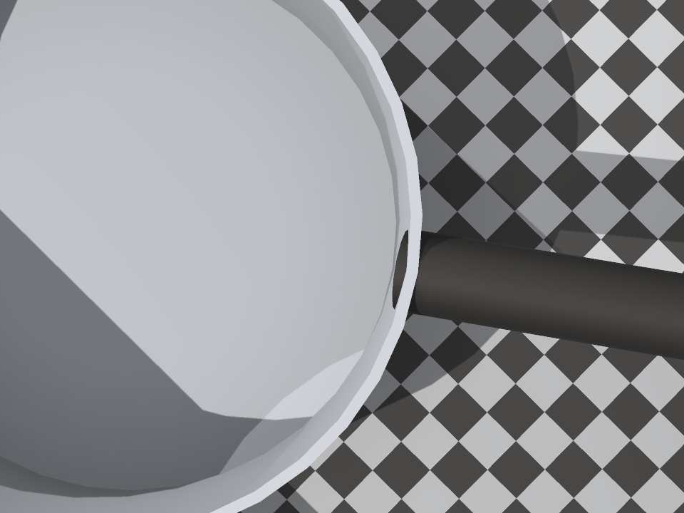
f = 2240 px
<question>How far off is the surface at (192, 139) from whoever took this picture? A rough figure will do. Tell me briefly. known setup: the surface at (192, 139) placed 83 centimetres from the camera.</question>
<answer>The camera is 83 centimetres from the surface at (192, 139).</answer>
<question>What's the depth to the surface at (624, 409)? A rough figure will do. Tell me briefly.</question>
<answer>83 centimetres.</answer>
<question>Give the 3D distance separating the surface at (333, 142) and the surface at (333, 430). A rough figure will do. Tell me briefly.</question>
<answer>15 centimetres</answer>
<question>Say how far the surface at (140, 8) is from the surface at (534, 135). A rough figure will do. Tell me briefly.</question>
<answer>It comes to 15 centimetres.</answer>
